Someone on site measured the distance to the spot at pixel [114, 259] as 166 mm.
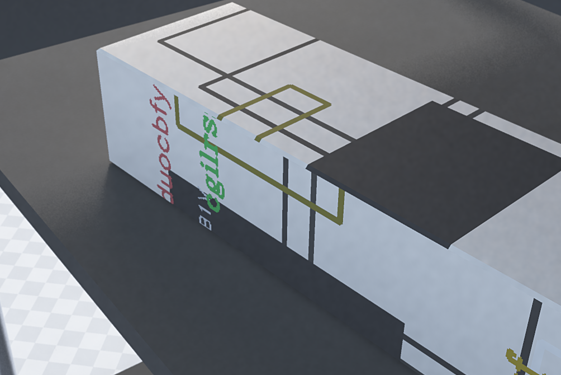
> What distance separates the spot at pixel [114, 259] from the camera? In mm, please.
166 mm
